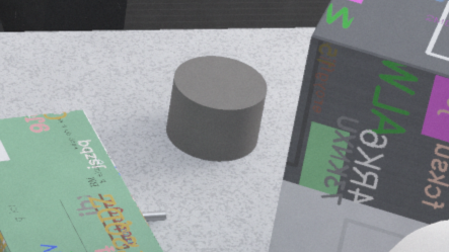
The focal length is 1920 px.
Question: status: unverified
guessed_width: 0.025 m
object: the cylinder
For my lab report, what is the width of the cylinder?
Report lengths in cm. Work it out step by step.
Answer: Depth ≈ 94.4 cm
Edges: (170, 101), (261, 116)
Span in pixels = √((261 - 170)² + (116 - 101)²) = 92 px
Actual span = depth · span in pixels / focal length = 94.4 · 92 / 1920 = 4.5 cm
